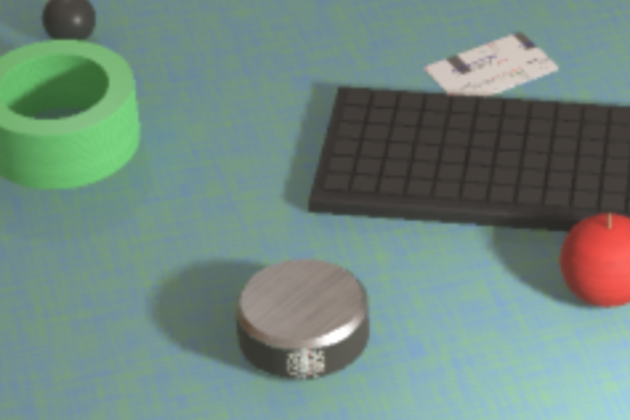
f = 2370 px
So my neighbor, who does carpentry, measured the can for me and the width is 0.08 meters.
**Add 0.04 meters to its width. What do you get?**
0.12 meters

